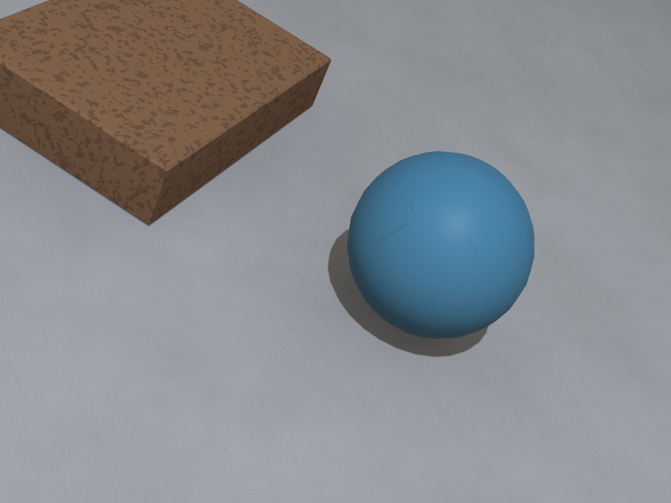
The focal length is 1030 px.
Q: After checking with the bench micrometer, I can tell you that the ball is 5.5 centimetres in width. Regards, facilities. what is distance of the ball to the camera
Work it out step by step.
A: Real span ≈ 5.5 cm, as given
Endpoints: (357, 203), (524, 286)
Span in pixels = sqrt((524 - 357)^2 + (286 - 203)^2) = 186 px
Distance = focal length * real span / span in pixels = 1030 * 5.5 / 186 = 30.5 cm
